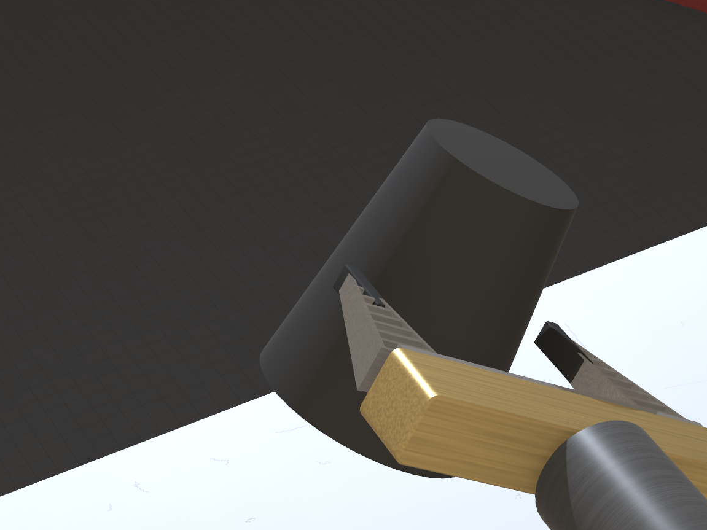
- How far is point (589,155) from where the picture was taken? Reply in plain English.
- The camera is 111.8 inches from point (589,155).
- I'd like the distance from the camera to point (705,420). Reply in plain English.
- Point (705,420) sits about 46.5 inches away.
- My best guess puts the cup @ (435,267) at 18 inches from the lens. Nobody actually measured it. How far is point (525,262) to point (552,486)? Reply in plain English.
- I get 4 inches.
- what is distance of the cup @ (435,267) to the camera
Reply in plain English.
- Roughly 30.8 inches.
